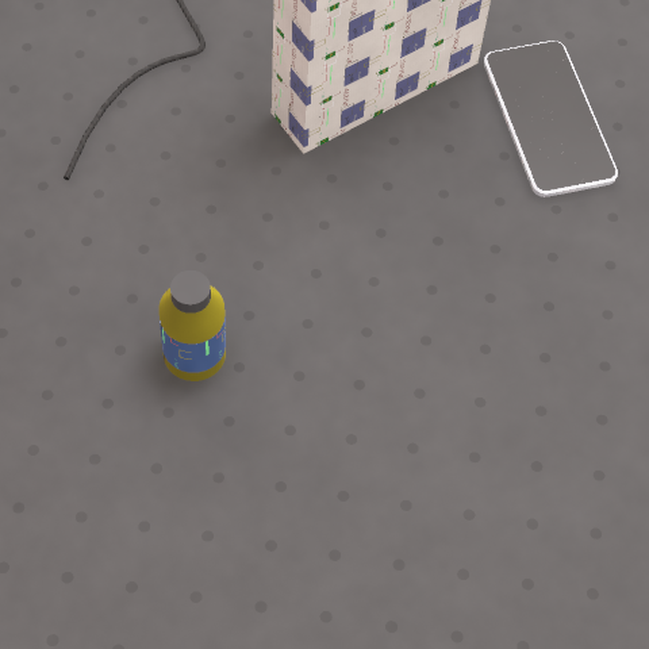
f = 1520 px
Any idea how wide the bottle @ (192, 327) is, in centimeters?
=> 4.8 cm.
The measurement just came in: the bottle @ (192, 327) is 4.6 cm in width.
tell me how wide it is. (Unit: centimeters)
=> 4.6 cm.
